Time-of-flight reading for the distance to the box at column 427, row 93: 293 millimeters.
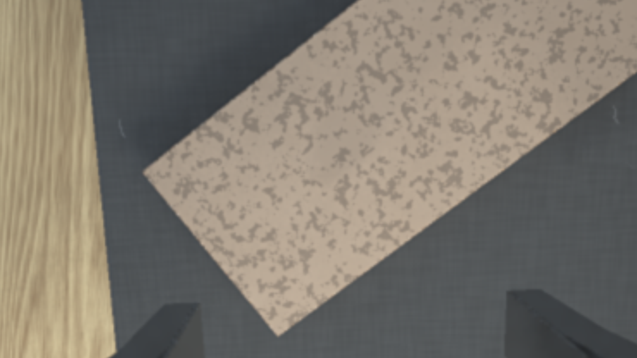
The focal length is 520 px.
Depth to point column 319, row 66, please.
~291 millimeters

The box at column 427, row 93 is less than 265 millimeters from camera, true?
Nope

